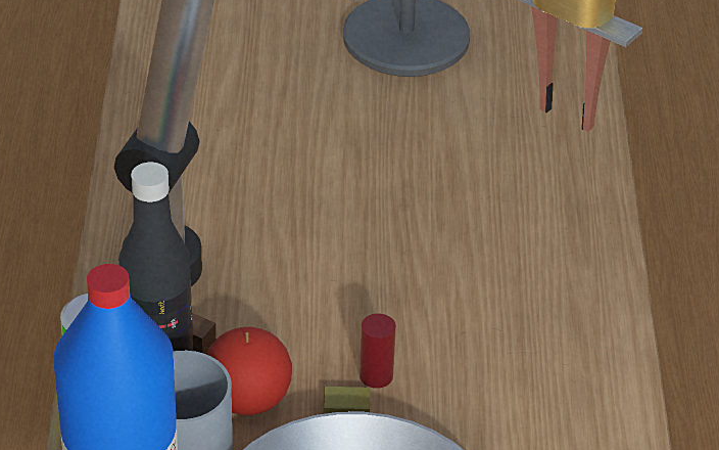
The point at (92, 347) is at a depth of 1.48m.
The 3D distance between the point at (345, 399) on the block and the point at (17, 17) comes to 1.62m.
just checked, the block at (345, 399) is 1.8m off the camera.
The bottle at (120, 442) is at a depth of 1.53m.
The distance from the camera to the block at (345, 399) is 1.8m.
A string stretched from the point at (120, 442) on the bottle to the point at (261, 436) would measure 0.22m.
